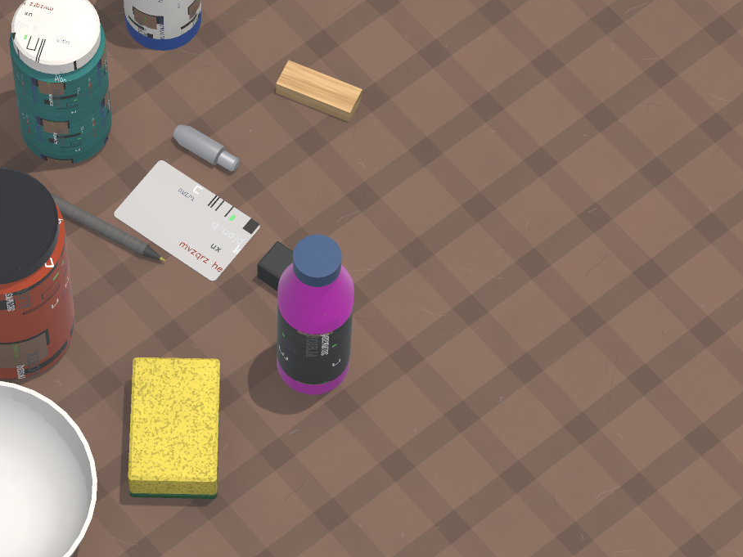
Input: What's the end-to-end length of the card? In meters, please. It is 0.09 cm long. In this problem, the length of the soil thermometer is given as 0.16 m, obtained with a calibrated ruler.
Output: About 0.09 m, going by the photo. Is 0.09 cm a typo?
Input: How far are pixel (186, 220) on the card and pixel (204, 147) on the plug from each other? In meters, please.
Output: 0.05 m
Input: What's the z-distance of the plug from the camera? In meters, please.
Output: 2.12 m
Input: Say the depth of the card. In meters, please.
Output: 2.11 m
